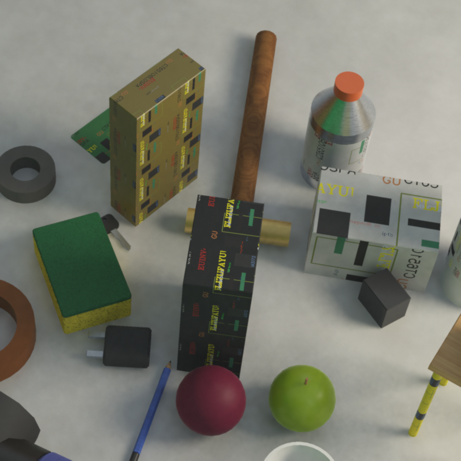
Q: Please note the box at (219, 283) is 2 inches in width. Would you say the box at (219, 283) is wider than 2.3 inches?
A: No.
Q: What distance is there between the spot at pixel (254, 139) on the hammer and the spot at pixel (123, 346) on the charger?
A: 9.4 inches.
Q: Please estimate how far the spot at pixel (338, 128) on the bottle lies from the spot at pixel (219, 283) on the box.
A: 8.5 inches.
